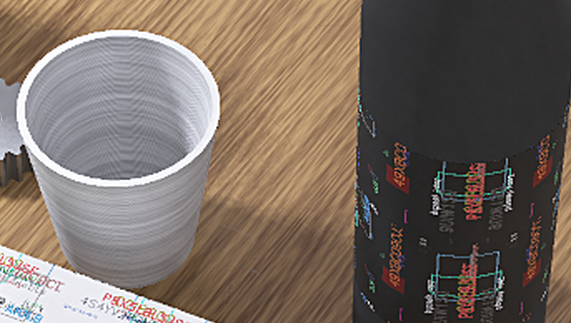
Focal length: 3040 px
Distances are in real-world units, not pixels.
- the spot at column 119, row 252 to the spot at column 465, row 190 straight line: 174mm.
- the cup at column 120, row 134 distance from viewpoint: 1223mm.
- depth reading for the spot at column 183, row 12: 1303mm.
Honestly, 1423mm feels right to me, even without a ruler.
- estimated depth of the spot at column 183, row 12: 1303mm.
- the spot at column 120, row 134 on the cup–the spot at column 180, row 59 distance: 54mm.
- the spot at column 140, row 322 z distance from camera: 1154mm.
